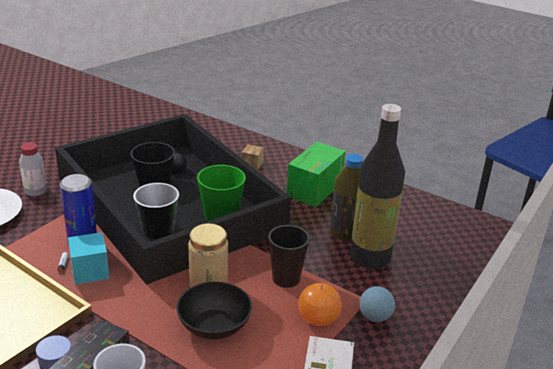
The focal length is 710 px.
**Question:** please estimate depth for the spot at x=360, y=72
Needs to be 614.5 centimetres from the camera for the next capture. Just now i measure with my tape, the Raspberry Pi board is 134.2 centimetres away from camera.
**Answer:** 410.6 centimetres

